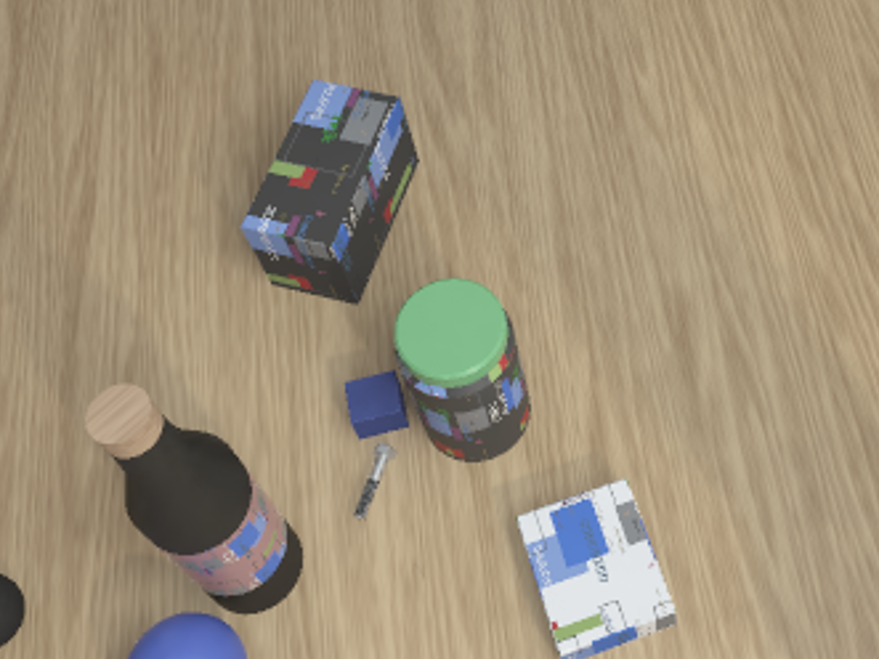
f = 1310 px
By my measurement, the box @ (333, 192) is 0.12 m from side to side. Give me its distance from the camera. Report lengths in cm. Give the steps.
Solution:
Physical size = 12.0 cm (given)
Edge pixels: (271, 163), (393, 216)
Apparent size = √((393 − 271)² + (216 − 163)²) = 133 px
Distance from the camera = focal length × physical size ÷ apparent size = 1310 × 12.0 ÷ 133 = 118.2 cm
